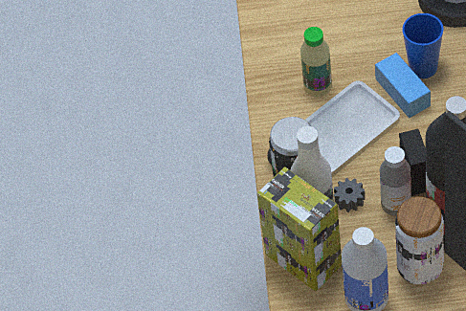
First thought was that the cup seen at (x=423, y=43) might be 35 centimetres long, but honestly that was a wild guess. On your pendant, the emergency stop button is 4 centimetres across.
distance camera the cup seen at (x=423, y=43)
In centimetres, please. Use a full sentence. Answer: In camera coordinates, the cup seen at (x=423, y=43) has a depth of 302 cm.
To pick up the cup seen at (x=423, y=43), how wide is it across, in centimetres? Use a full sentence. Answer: The cup seen at (x=423, y=43) measures 6 cm across.
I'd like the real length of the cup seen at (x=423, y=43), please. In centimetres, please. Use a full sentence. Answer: The longest visible dimension of the cup seen at (x=423, y=43) is 10 cm.
